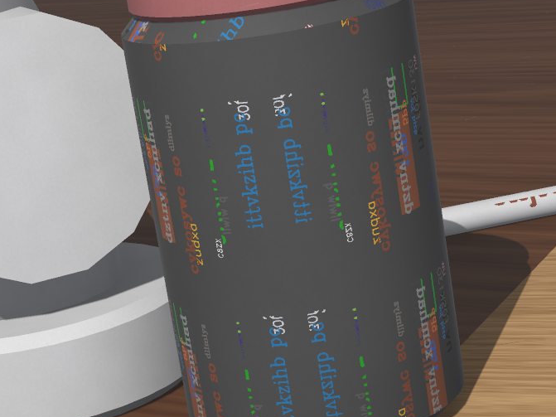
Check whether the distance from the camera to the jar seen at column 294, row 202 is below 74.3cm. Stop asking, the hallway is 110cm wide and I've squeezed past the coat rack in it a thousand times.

Yes

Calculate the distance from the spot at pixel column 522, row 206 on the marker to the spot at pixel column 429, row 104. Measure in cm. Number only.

25.9

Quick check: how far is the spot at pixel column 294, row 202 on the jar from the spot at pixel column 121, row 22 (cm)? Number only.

98.4

